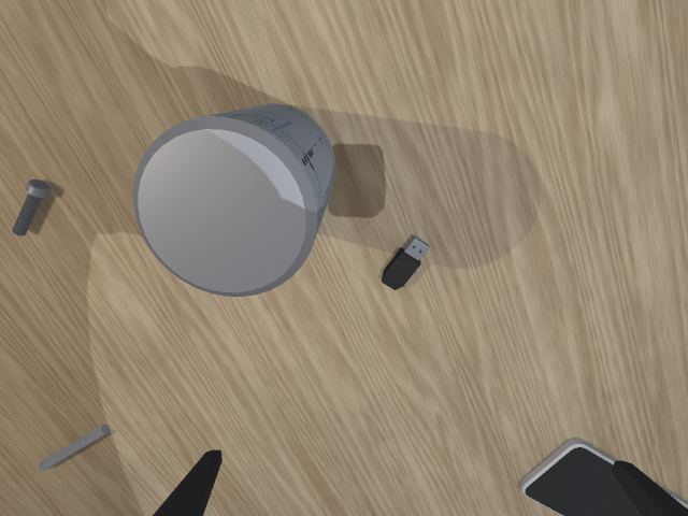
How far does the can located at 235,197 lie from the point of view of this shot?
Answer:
The range from the camera to the can located at 235,197 is 160 millimetres.
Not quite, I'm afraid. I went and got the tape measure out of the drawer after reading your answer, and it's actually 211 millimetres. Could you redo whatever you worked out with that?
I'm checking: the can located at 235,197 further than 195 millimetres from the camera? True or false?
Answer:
True
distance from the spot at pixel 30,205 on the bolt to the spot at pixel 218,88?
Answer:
The straight-line distance between the spot at pixel 30,205 on the bolt and the spot at pixel 218,88 is 195 millimetres.
